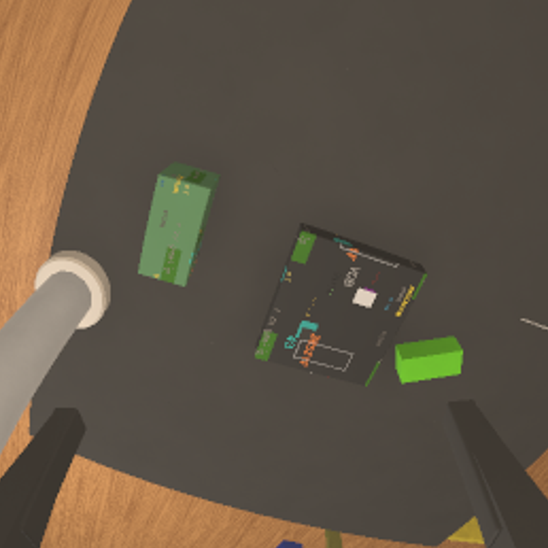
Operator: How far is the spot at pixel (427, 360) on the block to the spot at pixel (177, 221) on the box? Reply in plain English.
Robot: About 30.8 cm, straight-line.
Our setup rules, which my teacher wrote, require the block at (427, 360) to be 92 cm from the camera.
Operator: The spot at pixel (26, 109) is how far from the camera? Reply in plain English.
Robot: Depth: 123 cm.
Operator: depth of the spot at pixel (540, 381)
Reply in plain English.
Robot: 51.1 cm from the camera.
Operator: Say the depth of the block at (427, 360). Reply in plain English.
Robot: About 45.7 cm.
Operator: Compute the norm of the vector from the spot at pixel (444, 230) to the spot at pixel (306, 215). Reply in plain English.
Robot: 14.6 cm
